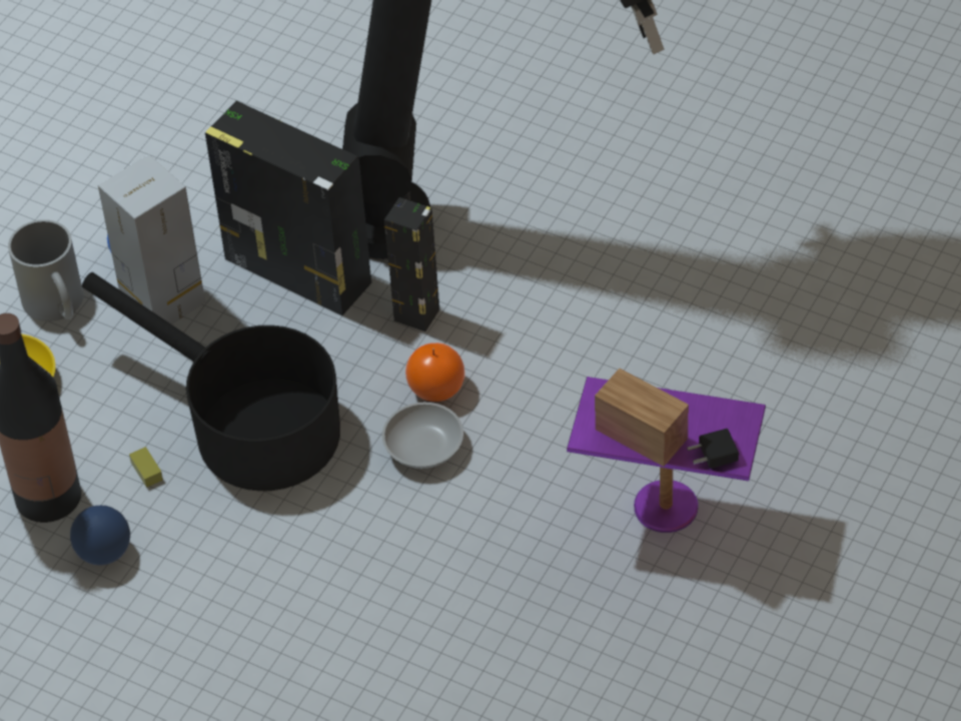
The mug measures 7cm across.
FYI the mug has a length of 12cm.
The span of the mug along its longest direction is 12cm.
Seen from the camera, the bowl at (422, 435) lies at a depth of 346cm.
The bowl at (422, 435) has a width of 9cm.
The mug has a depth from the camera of 352cm.
